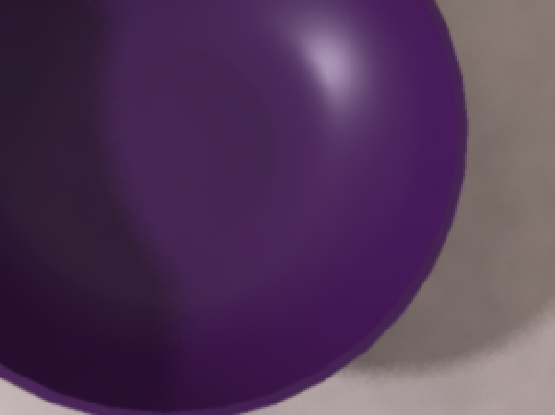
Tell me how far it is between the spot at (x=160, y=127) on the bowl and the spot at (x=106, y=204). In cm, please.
about 3.1 cm
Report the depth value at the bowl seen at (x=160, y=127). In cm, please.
about 27 cm
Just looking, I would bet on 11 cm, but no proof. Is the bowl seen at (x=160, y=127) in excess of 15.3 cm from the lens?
yes
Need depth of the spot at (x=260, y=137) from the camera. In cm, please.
about 27.5 cm
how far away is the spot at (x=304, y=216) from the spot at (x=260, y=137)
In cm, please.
about 3.1 cm
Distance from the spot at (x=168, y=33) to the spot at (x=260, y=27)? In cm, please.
about 3.2 cm
